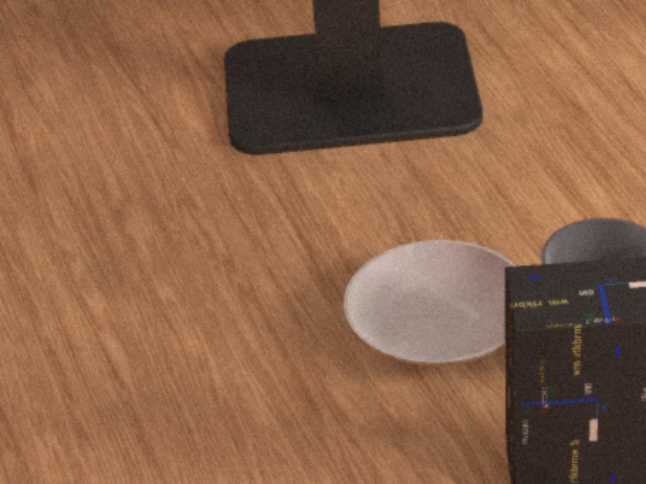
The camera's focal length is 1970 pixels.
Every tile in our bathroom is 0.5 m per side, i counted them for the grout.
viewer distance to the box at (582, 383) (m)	1.3
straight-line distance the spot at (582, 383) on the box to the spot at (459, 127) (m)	0.5
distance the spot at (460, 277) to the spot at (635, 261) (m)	0.3
